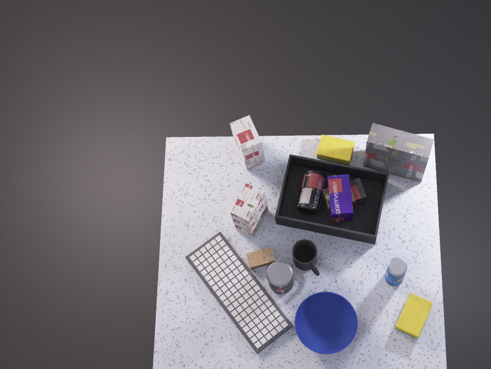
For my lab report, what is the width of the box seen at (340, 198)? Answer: Approx. 0.06 m.
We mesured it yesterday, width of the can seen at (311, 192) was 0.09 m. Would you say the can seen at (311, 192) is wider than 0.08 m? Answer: Yep.
